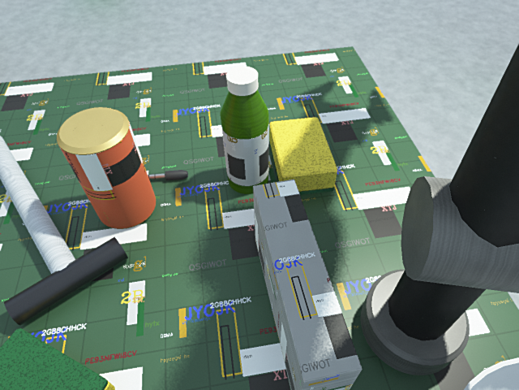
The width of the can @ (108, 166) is 6.4 cm.
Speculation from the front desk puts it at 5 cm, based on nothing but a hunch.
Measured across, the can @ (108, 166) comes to 6.4 cm.
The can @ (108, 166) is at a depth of 35.5 cm.
